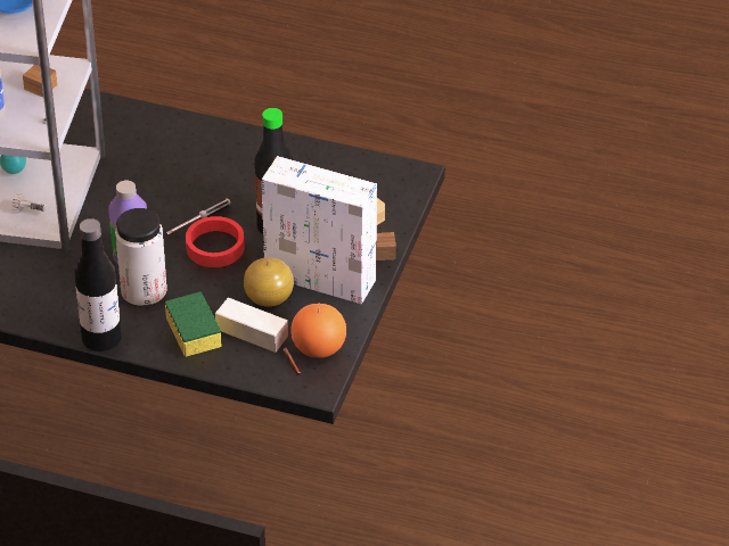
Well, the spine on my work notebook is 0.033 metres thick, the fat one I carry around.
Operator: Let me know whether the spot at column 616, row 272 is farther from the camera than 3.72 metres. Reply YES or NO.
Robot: YES
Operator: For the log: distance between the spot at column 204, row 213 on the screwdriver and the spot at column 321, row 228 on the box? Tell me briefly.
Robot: The distance is about 0.28 metres.
